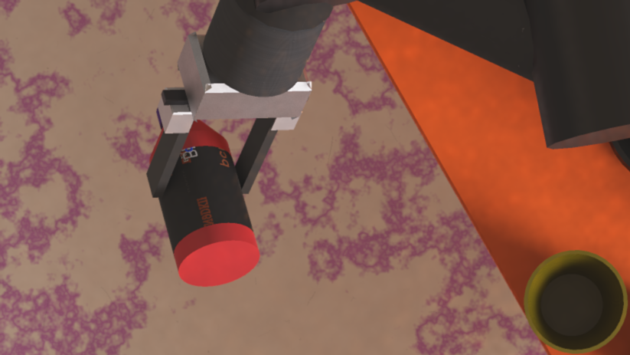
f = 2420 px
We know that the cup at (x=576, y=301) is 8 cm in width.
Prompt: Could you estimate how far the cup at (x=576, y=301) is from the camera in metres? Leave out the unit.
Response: 1.96

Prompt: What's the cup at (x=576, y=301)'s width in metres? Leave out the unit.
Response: 0.08

